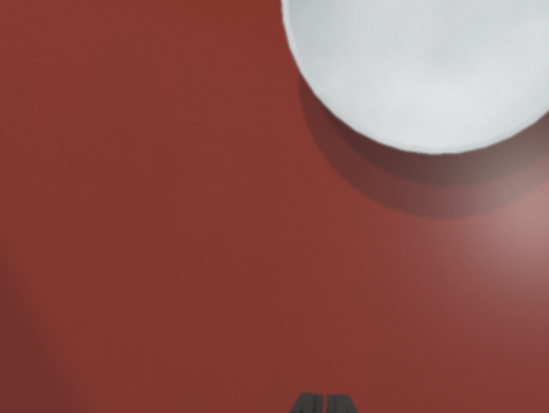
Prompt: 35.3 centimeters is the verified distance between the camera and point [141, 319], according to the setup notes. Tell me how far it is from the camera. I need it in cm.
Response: 35.3 centimeters

